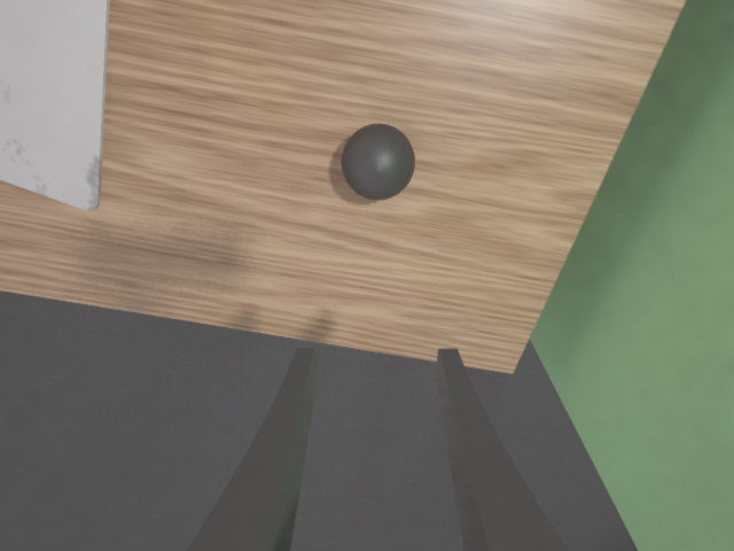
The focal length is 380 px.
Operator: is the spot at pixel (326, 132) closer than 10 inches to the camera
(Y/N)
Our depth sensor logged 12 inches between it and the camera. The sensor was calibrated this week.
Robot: N
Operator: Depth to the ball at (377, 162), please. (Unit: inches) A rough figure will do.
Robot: That's 10 inches.
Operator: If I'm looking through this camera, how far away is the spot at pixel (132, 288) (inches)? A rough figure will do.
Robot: Depth: 15 inches.
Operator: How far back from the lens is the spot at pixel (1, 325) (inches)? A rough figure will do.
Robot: That's 75 inches.
